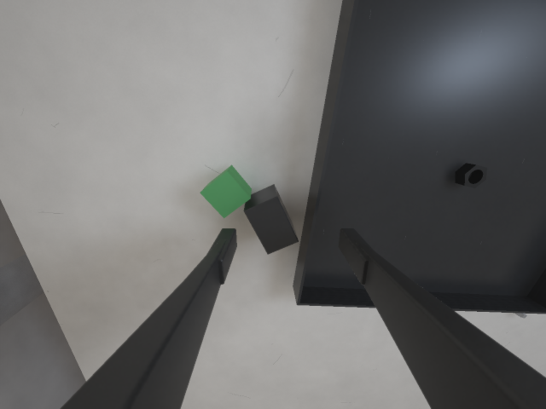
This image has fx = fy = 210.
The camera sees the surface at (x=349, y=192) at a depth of 19 cm.
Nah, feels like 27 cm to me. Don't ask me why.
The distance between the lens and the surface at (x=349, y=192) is 19 cm.
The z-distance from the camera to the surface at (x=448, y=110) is 17 cm.
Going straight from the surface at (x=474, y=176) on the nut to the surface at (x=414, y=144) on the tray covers 7 cm.
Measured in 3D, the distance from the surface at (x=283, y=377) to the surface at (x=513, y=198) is 34 cm.
